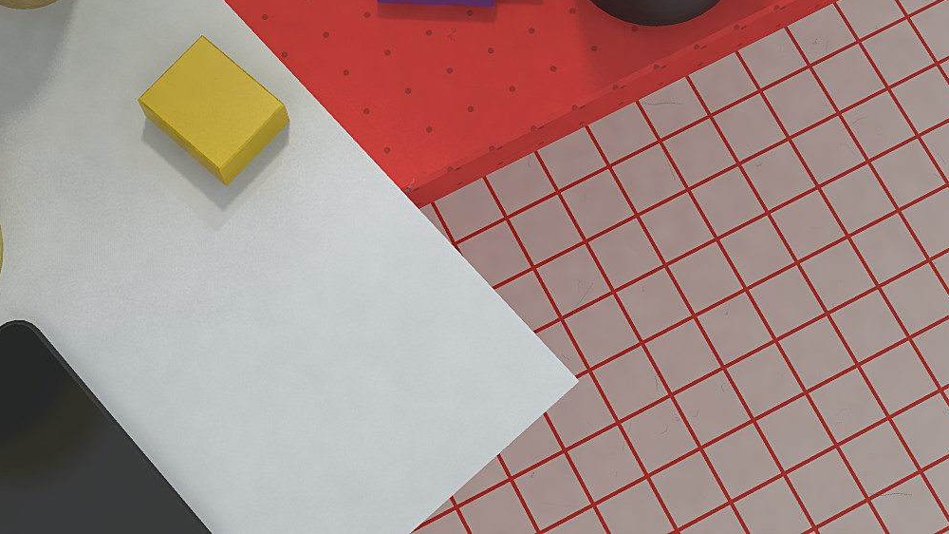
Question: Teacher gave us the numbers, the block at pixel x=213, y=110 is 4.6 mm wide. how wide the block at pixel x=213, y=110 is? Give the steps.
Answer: 4.6 mm can't be right, so I'll go by the picture.
Distance from the camera: about 79.4 cm
Edges: (167, 69), (260, 150)
Apparent size = sqrt((260 - 167)^2 + (150 - 69)^2) = 123 px
Focal length: about 2120 px
True size = distance from the camera * apparent size / focal length = 79.4 * 123 / 2120 = 4.6 cm
